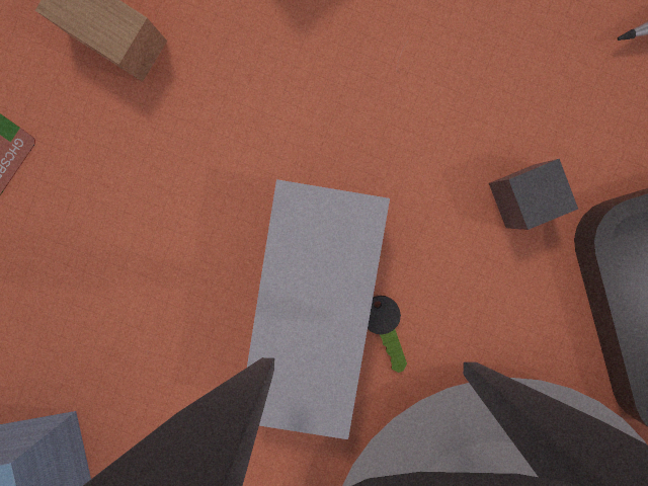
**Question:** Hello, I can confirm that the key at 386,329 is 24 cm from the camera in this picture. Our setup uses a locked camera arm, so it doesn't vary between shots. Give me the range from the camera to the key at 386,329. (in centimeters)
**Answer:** 24 cm

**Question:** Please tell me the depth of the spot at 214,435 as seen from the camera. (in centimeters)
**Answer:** around 9.7 cm

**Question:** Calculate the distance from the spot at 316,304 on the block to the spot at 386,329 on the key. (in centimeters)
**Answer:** around 5.4 cm

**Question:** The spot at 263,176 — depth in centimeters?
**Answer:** around 23.8 cm

